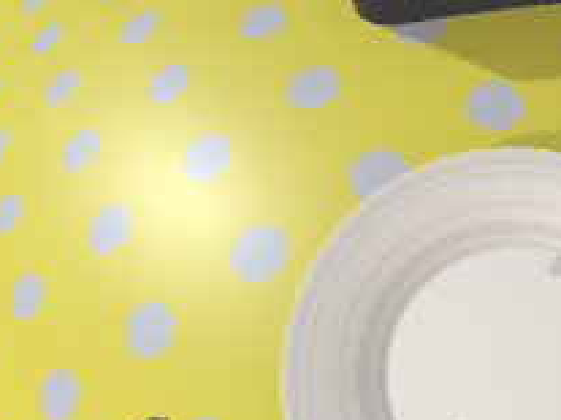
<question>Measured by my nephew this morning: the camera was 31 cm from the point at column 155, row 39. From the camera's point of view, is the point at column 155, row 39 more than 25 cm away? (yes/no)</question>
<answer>yes</answer>
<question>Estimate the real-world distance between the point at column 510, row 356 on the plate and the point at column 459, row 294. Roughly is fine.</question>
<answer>3 cm</answer>
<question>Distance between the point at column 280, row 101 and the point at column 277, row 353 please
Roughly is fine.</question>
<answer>11 cm</answer>
